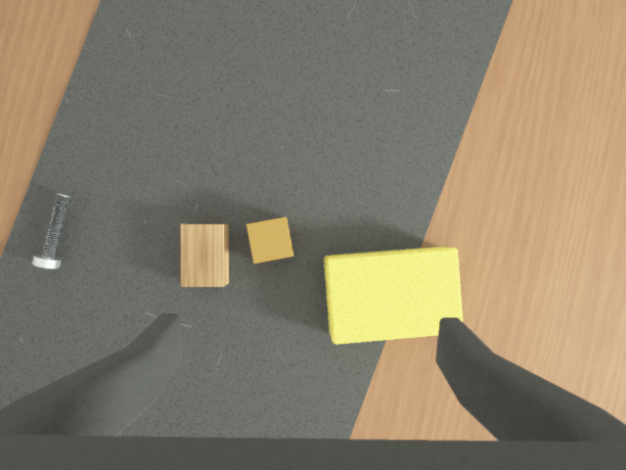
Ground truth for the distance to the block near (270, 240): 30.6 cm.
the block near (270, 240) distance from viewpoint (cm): 30.6
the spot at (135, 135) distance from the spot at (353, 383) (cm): 28.4
